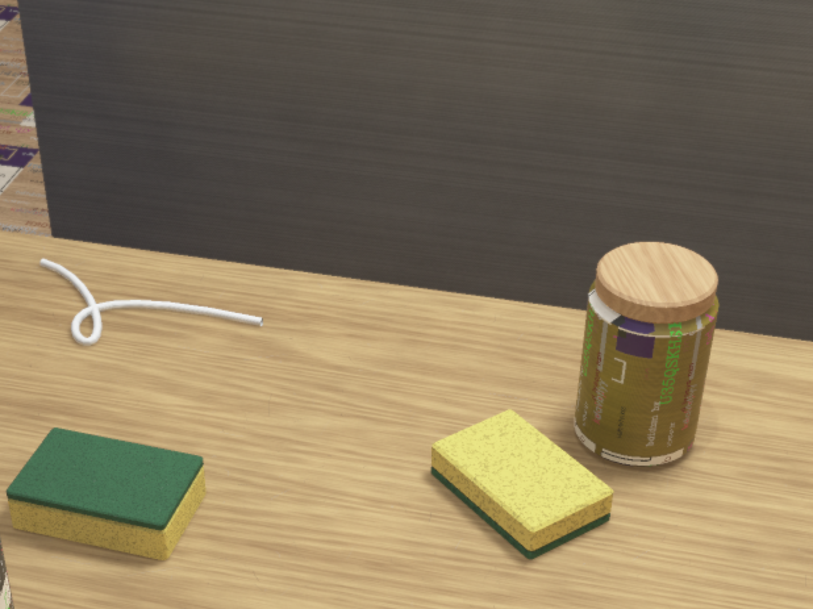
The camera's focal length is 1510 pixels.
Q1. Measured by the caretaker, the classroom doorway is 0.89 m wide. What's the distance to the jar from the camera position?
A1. 0.907 m

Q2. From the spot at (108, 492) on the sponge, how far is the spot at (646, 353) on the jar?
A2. 0.334 m

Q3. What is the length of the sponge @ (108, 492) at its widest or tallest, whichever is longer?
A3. 0.11 m

